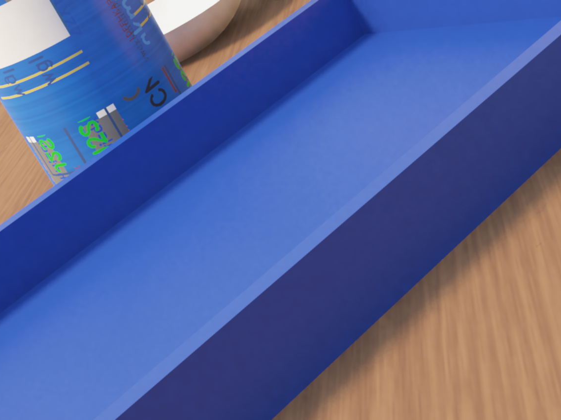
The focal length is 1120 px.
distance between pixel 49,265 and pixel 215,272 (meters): 0.097
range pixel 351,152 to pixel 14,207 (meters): 0.215
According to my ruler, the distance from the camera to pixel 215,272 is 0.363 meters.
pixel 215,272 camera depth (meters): 0.363
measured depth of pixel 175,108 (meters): 0.458
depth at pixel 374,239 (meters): 0.294
